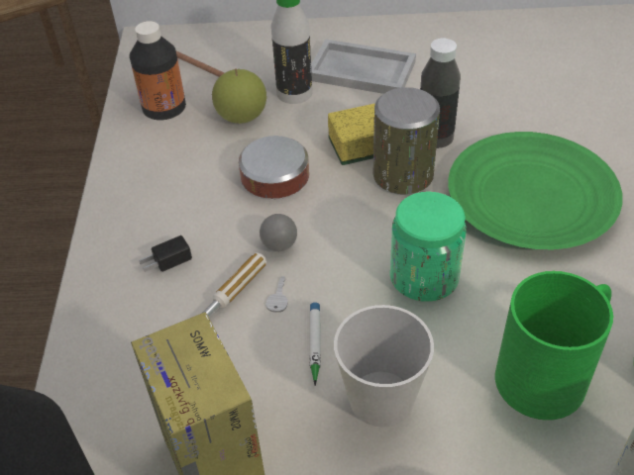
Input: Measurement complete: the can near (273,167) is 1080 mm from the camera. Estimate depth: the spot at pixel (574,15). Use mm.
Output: 1369
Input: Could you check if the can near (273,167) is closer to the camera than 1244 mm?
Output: yes
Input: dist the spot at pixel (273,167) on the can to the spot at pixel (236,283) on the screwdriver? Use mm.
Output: 187
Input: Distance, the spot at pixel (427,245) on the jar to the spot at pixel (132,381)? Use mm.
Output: 358
